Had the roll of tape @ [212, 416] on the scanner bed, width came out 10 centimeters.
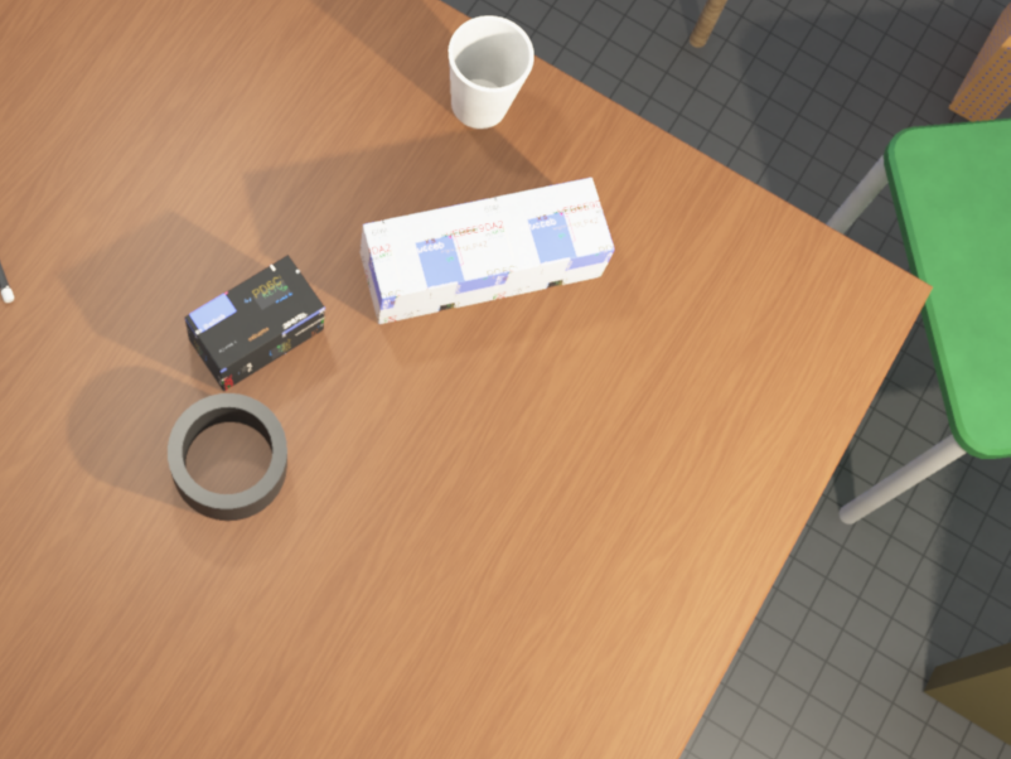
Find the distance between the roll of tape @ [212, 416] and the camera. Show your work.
Real span: about 10.0 cm (from the question)
Edge pixels: (168, 457), (286, 457)
Span in pixels = 286 - 168 = 118 px
Focal length: about 1570 px
Distance = focal length * real span / span in pixels = 1570 * 10.0 / 118 = 133.1 cm
